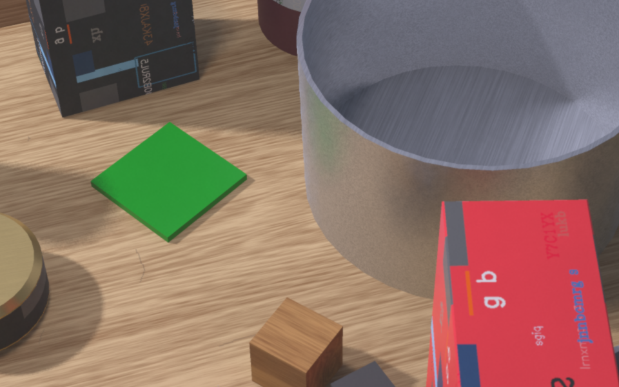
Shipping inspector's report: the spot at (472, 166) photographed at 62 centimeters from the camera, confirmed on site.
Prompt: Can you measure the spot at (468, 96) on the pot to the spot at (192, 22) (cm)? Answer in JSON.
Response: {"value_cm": 15.1}

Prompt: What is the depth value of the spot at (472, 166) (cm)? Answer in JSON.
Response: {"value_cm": 62}

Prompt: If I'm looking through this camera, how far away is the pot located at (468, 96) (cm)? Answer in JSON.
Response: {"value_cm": 77.9}

